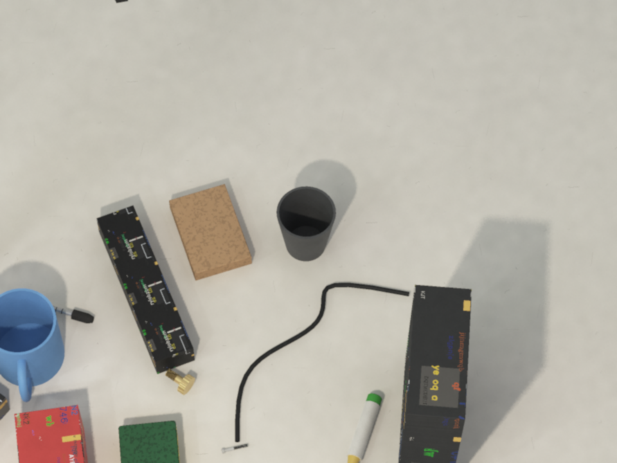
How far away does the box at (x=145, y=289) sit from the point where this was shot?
It's roughly 2.3 m from the lens.
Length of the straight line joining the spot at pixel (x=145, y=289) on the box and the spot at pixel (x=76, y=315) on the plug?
I get 0.09 m.
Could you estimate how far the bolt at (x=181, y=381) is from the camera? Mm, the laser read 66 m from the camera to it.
Roughly 2.26 m. The 66 m figure must have the wrong number or unit.
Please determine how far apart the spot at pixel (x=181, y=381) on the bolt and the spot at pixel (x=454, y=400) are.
roughly 0.36 m
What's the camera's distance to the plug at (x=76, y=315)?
The camera is 2.31 m from the plug at (x=76, y=315).
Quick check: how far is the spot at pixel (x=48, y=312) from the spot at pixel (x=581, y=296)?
About 0.63 m, straight-line.
